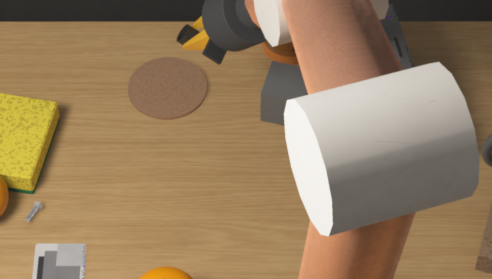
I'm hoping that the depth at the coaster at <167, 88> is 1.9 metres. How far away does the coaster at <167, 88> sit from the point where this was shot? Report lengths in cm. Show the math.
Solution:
Physical span ~ 9.0 cm
Endpoints: (128, 88), (206, 88)
Span in pixels = 206 - 128 = 78 px
Focal length ~ 1530 px
Depth = focal length * physical span / span in pixels = 1530 * 9.0 / 78 = 176.5 cm
